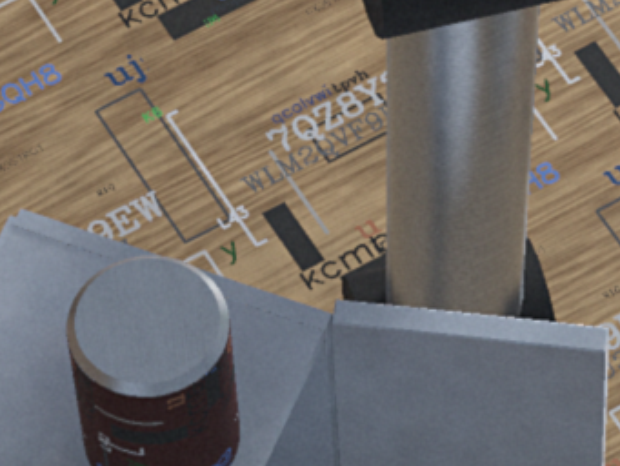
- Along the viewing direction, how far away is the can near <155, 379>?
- Around 2.16 m.
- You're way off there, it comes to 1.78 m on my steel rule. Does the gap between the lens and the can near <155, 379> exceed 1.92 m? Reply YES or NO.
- NO
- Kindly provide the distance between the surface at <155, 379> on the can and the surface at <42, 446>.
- Straight line: 0.11 m.
